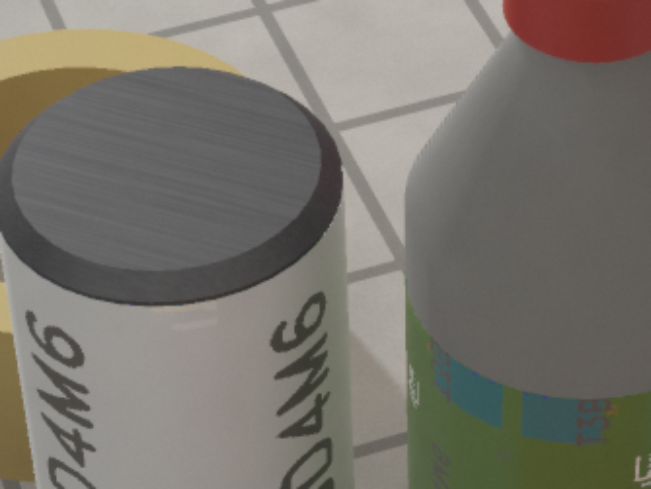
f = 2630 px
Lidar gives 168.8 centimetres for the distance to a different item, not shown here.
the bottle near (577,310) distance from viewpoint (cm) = 44.8
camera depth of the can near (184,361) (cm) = 48.2
